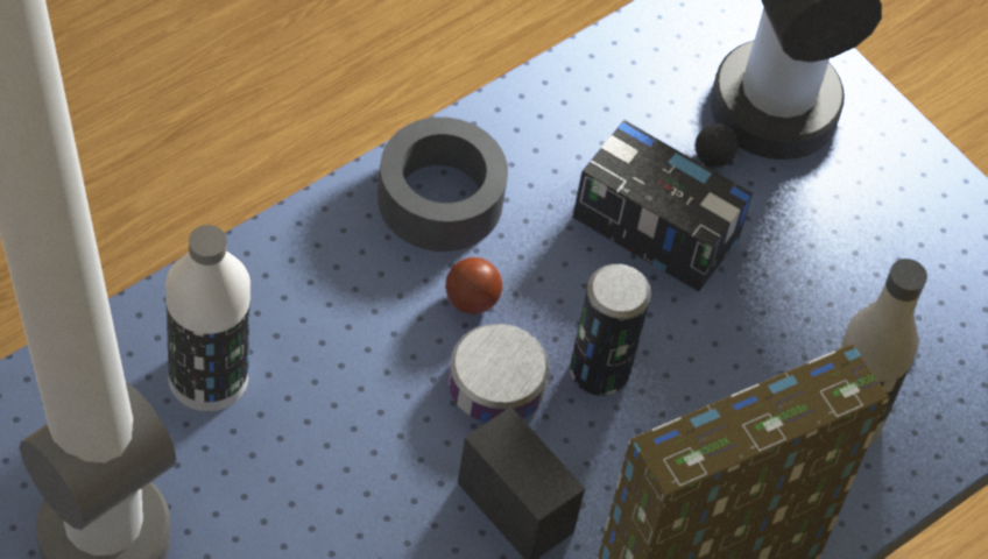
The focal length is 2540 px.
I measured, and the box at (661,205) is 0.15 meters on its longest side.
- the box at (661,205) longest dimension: 0.15 meters.
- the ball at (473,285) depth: 2.19 meters.
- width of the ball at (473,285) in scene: 0.05 meters.
